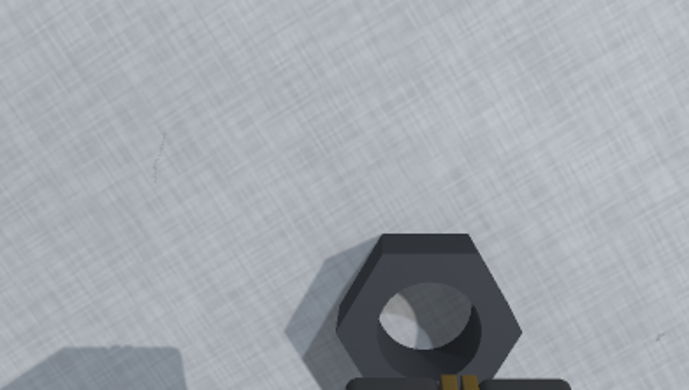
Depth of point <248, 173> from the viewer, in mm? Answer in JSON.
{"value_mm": 201}

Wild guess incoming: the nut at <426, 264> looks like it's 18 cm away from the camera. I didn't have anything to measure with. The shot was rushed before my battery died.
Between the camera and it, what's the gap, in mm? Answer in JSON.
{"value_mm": 182}

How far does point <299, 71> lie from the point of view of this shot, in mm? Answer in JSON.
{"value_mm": 196}

